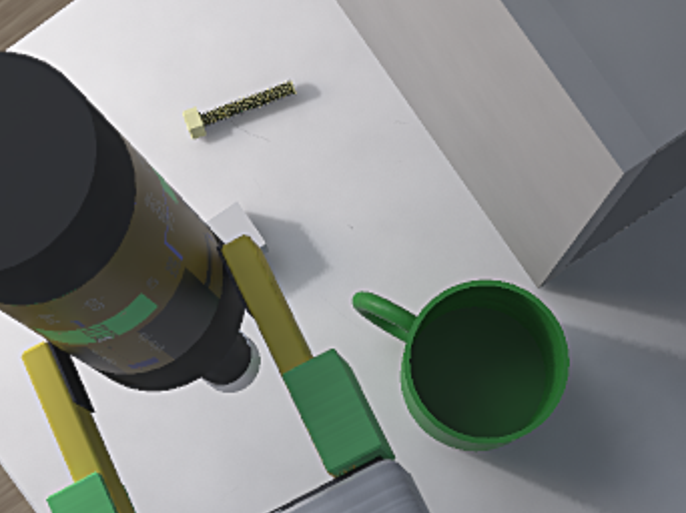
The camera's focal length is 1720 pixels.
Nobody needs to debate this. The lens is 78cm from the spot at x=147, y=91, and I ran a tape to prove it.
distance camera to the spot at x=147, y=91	78cm
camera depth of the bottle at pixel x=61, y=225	42.1cm
